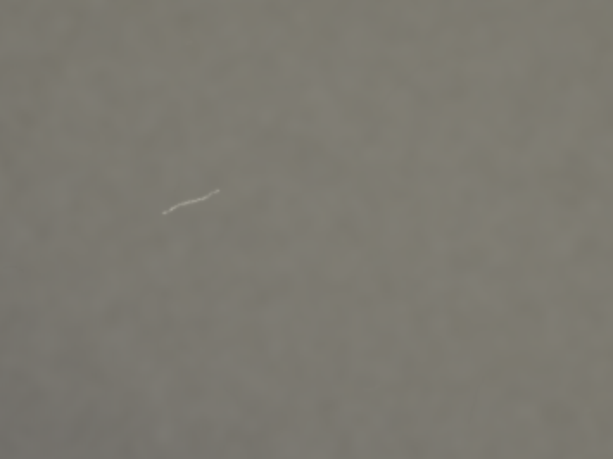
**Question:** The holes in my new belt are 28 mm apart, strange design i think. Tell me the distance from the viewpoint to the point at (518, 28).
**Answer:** ~122 mm

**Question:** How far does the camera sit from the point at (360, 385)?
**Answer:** ~147 mm

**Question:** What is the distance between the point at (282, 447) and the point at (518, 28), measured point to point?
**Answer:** ~64 mm

